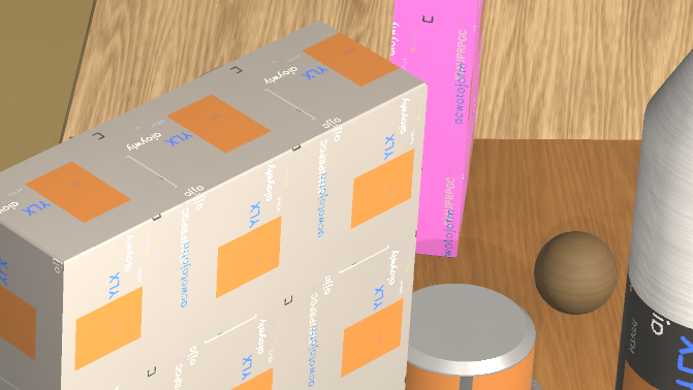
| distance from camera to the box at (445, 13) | 2.28 meters. |
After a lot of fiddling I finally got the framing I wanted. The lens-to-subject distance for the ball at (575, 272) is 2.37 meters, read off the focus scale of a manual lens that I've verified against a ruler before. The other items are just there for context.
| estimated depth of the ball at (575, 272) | 2.37 meters. |
